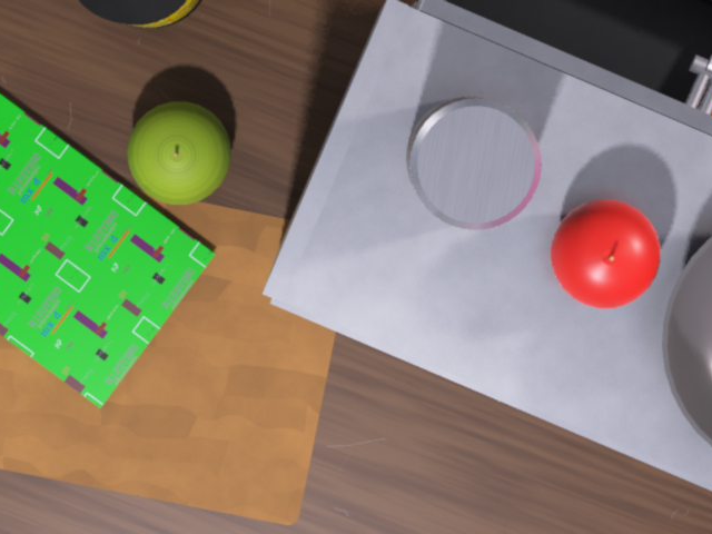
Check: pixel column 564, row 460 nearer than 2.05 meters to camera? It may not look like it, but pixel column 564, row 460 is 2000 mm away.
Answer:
yes
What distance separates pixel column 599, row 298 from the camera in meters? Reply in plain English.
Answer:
1.55 meters from the camera.
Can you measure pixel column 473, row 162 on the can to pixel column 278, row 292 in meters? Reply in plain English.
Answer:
0.17 meters
